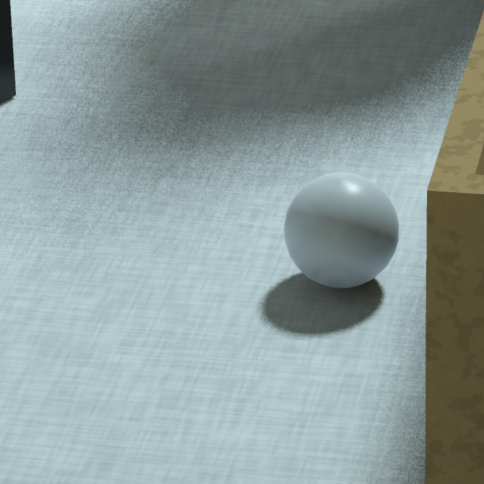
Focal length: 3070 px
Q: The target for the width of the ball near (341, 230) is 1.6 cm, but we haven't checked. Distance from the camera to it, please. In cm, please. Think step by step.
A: Actual span ~ 2.5 cm
Edge pixels: (284, 230), (398, 230)
Span in the image = 398 - 284 = 114 px
Depth = focal length * actual span / span in the image = 3070 * 2.5 / 114 = 67.3 cm
